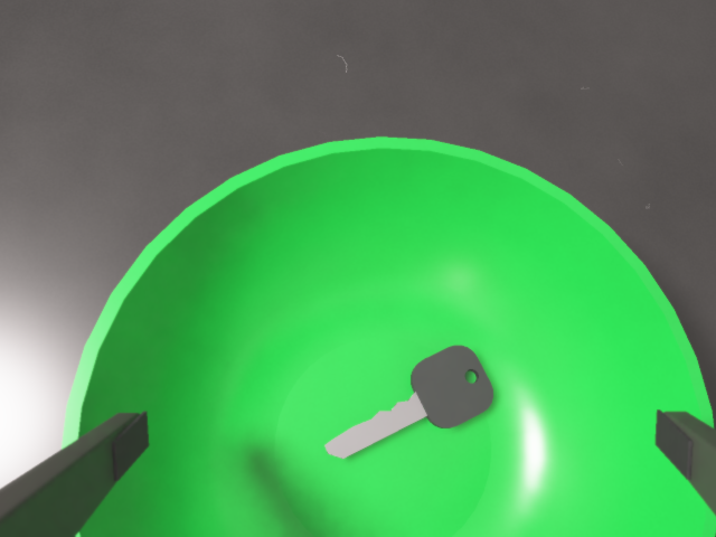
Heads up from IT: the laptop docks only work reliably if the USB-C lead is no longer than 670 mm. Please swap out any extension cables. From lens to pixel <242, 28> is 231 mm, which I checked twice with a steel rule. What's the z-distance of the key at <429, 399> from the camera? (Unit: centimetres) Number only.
19.5

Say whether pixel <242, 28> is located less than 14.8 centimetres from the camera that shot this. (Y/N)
N

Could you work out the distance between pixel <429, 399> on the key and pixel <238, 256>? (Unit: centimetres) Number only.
6.5

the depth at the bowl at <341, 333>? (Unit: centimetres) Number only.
20.1

